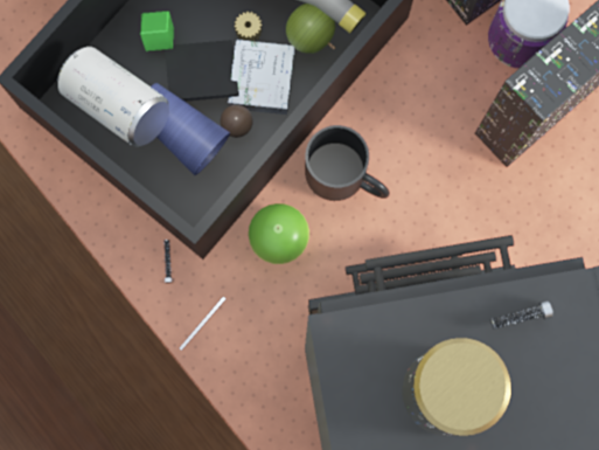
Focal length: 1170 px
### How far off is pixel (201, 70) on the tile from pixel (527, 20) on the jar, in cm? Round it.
39 cm

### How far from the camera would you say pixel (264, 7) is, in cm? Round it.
148 cm

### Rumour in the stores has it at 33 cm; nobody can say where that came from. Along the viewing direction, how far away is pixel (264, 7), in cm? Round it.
148 cm

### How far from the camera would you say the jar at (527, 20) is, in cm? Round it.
136 cm

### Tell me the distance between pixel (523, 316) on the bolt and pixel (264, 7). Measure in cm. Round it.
63 cm

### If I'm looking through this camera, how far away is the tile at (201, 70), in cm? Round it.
144 cm

